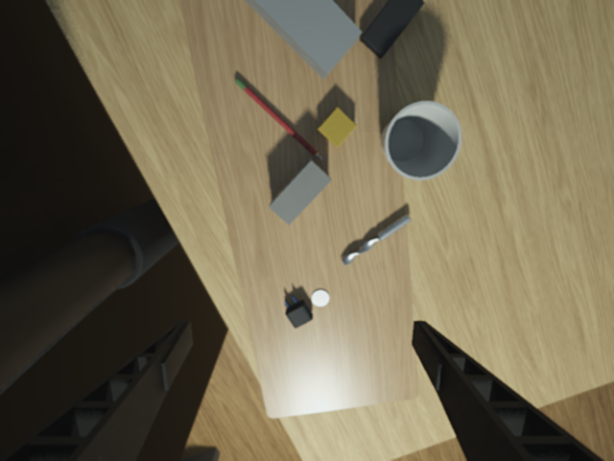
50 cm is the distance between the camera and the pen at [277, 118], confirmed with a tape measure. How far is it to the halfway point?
25 cm
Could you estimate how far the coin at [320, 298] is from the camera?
58.2 cm
